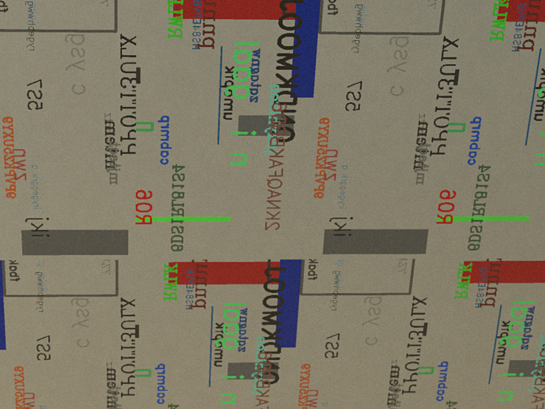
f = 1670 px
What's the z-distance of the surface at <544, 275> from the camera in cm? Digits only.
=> 45.5
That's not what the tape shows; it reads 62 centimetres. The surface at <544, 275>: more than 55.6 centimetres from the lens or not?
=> yep
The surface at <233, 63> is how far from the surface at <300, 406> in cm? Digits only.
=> 15.4
